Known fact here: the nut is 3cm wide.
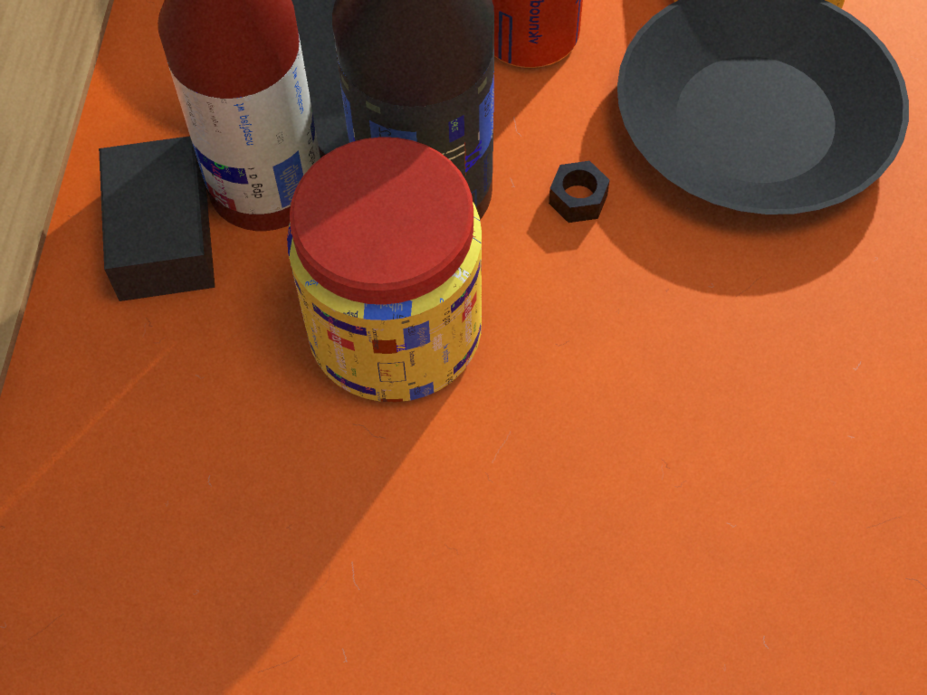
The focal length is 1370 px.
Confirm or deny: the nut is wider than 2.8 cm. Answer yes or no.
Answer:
Yes
